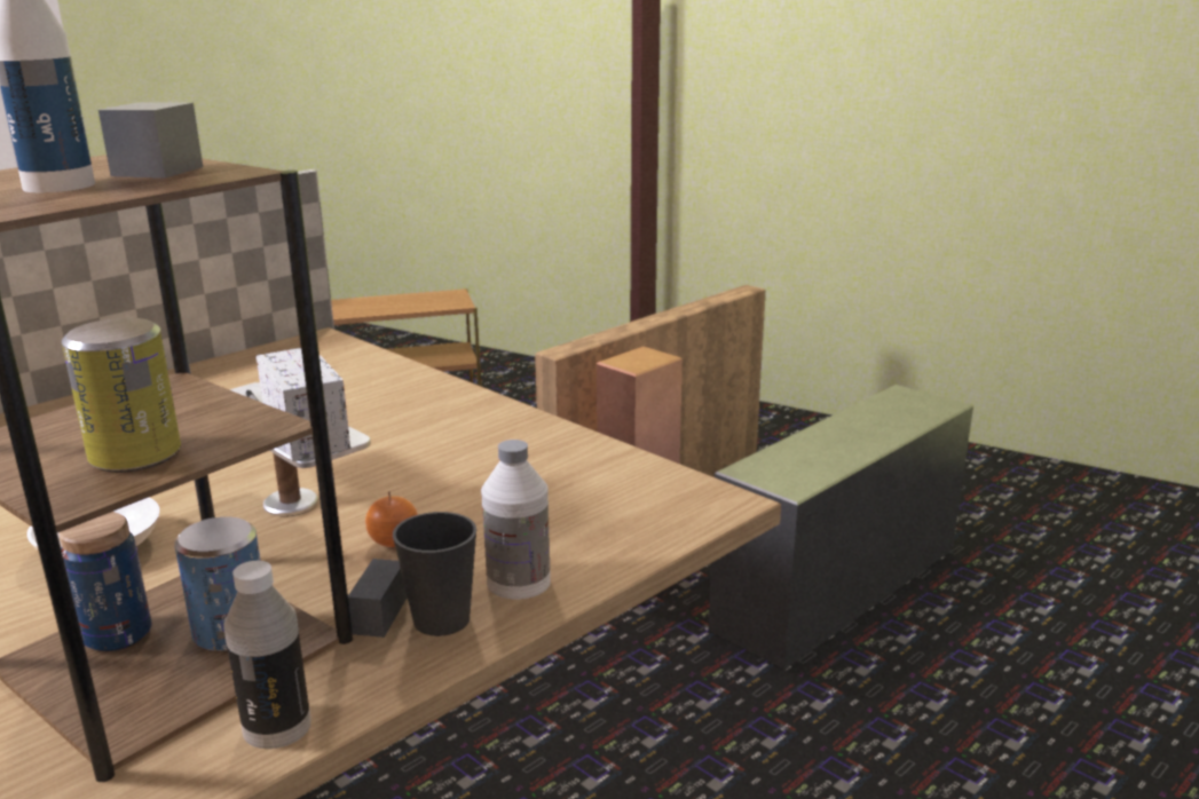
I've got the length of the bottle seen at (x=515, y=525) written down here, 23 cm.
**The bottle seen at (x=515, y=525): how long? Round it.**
23 cm

